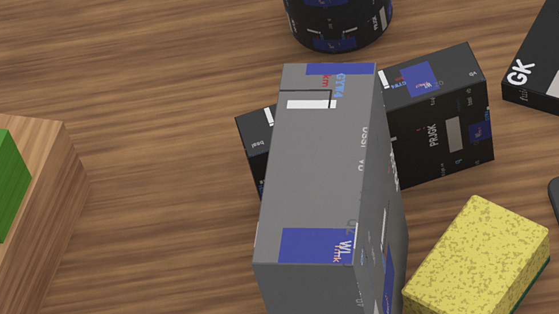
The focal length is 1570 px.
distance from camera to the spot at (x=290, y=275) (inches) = 35
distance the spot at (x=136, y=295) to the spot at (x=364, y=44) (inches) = 10
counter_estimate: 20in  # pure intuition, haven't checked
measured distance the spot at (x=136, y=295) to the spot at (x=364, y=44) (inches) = 10
